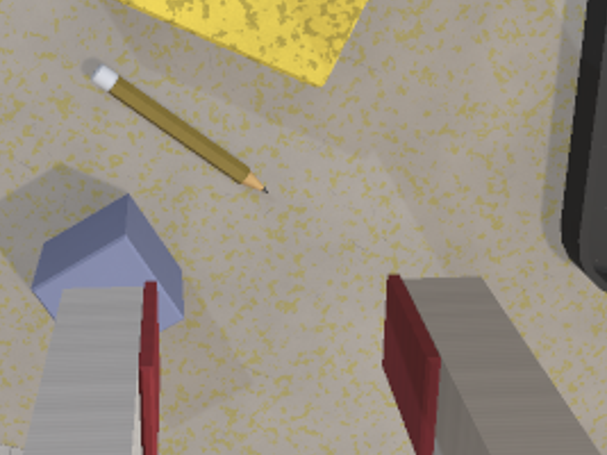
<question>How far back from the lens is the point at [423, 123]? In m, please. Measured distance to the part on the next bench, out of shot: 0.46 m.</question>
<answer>roughly 0.396 m</answer>
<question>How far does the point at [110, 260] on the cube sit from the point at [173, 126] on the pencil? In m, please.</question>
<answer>roughly 0.064 m</answer>
